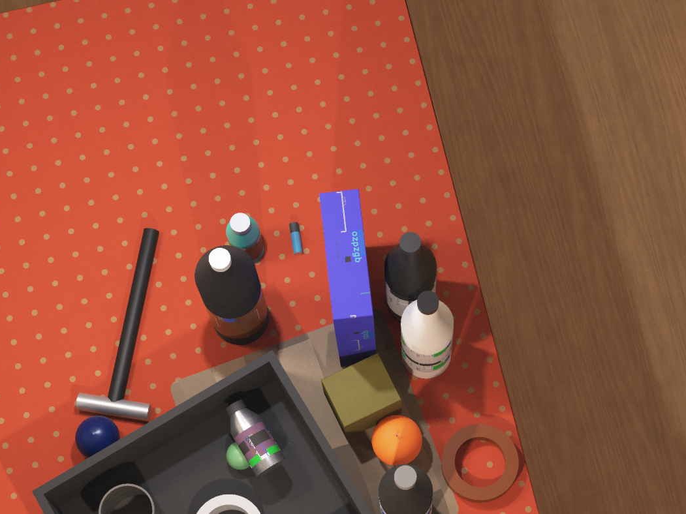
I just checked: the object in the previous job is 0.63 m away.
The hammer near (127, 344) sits 2.67 m from the camera.
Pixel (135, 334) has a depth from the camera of 2.68 m.
